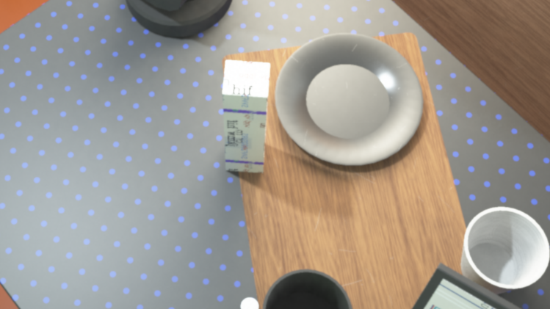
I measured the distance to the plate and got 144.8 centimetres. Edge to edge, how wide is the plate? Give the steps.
Depth ≈ 144.8 cm (given)
Edges: (275, 99), (422, 99)
Apparent size = 422 - 275 = 147 px
Focal length ≈ 920 px
True size = depth · apparent size / focal length = 144.8 · 147 / 920 = 23.1 cm
